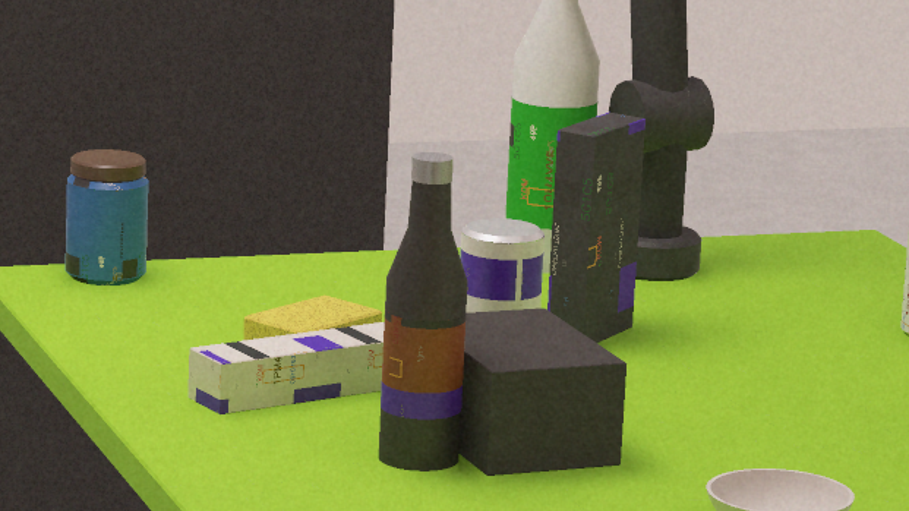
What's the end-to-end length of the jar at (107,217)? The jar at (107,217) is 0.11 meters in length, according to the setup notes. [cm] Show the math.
Real size ≈ 11.0 cm (from the question)
There's nothing to calculate: the length is 11.0 cm.
